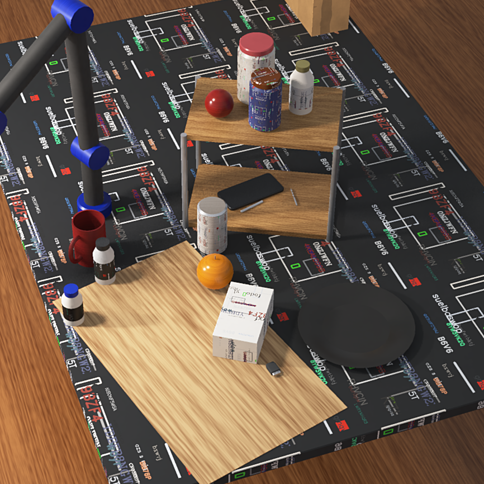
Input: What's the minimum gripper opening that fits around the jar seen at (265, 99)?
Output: Maybe 7 cm.
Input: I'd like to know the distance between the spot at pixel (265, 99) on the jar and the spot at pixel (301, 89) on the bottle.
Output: approx 11 cm
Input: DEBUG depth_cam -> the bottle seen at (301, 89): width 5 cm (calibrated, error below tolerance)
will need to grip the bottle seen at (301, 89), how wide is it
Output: It's 5 cm.
